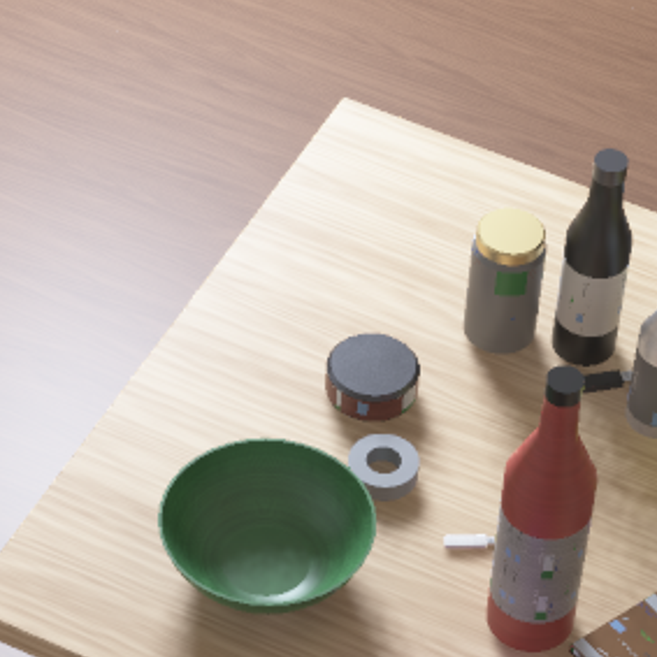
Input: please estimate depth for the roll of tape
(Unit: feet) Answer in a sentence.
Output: The camera depth at the roll of tape is 8.8ft.
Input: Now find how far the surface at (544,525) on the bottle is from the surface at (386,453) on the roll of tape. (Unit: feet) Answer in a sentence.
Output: From the surface at (386,453) on the roll of tape to the surface at (544,525) on the bottle it is 0.9ft.
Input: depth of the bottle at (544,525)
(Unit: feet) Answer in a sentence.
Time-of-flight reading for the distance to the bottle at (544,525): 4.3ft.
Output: Along the camera's viewing axis, the bottle at (544,525) is 4.3ft out.
